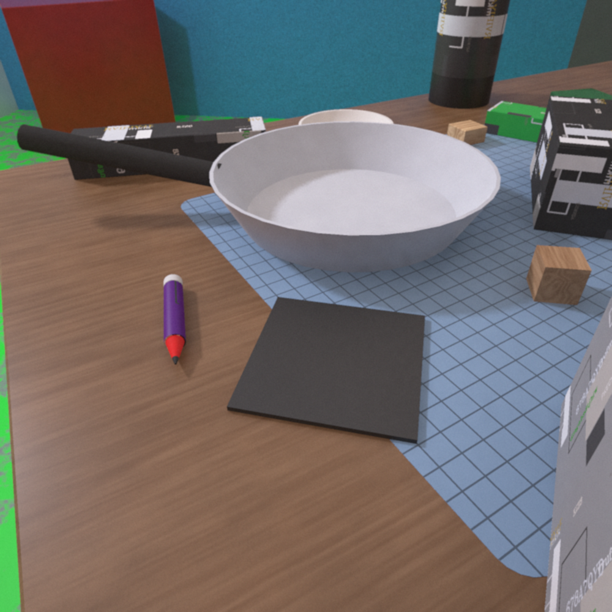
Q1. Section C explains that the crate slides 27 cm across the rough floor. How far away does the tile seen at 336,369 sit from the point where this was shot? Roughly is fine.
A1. approximately 28 cm

